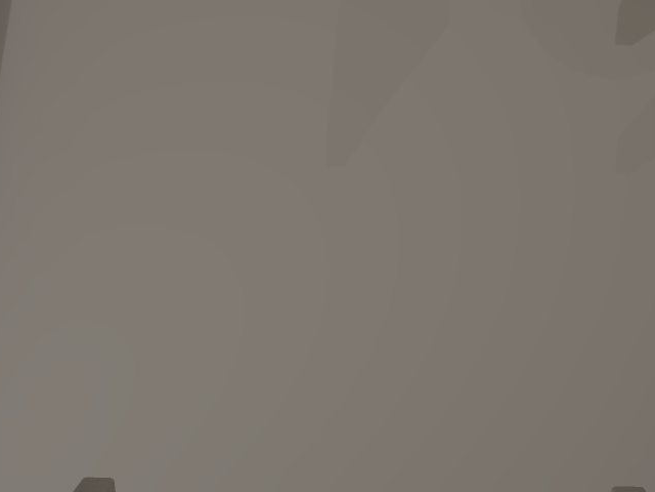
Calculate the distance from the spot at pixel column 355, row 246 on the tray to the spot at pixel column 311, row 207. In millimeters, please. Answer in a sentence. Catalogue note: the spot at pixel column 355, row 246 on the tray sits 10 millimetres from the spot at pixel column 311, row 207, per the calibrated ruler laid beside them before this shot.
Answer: A straight line from the spot at pixel column 355, row 246 on the tray to the spot at pixel column 311, row 207 would be 10 millimetres long.
